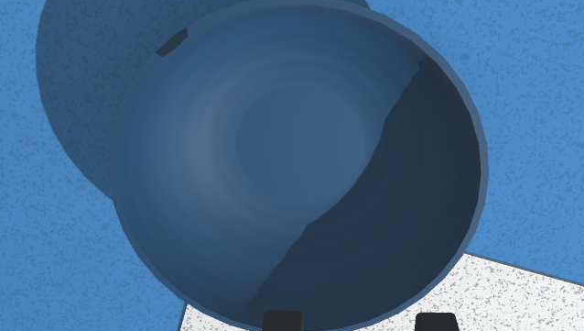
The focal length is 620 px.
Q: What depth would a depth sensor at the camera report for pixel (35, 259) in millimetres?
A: Approx. 319mm.
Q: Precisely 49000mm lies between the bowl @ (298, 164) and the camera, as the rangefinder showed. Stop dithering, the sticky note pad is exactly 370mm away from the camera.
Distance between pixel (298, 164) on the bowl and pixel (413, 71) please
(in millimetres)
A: Approx. 70mm.
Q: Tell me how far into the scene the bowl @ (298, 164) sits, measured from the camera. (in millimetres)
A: 49000mm can't be right. It looks like about 284mm.
